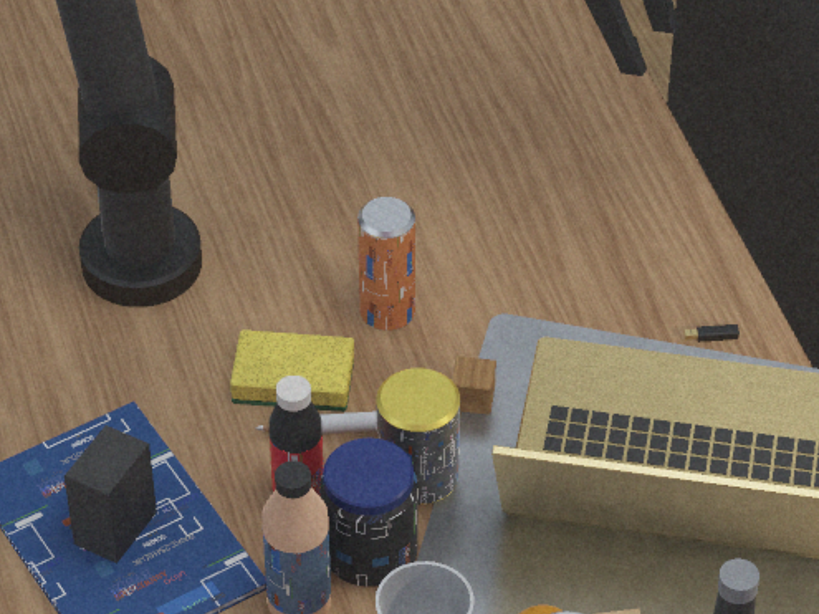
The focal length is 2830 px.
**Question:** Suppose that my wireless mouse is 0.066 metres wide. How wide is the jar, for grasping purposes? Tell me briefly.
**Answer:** Measured across, the jar comes to 0.08 metres.

